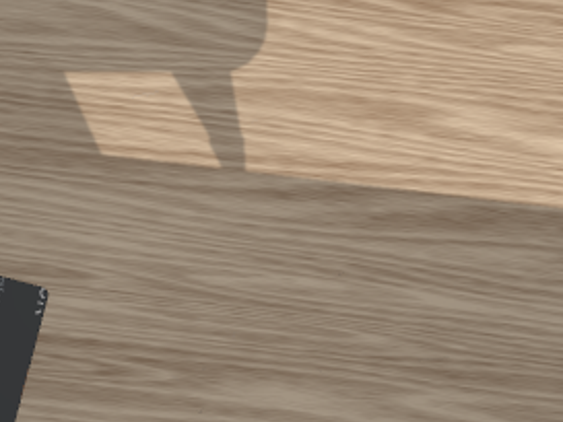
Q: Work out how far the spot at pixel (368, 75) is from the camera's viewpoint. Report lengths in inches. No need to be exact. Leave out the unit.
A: 8
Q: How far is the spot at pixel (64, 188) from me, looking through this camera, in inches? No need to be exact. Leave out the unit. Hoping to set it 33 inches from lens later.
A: 8
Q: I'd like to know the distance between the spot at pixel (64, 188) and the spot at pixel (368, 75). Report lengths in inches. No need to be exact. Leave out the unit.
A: 5
